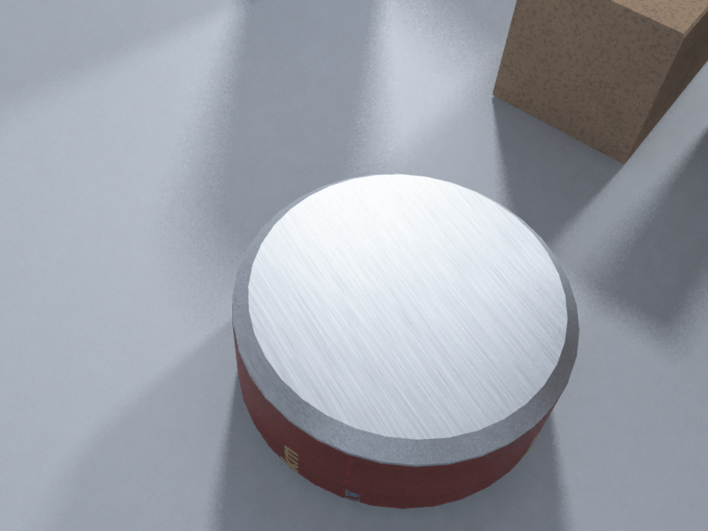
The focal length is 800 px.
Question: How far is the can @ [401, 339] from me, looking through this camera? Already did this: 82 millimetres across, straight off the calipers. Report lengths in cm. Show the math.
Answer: True span = 8.2 cm (as stated)
Opposite edges: (245, 252), (544, 422)
Span in the image = sqrt((544 - 245)^2 + (422 - 252)^2) = 344 px
Depth = focal length * true span / span in the image = 800 * 8.2 / 344 = 19.1 cm
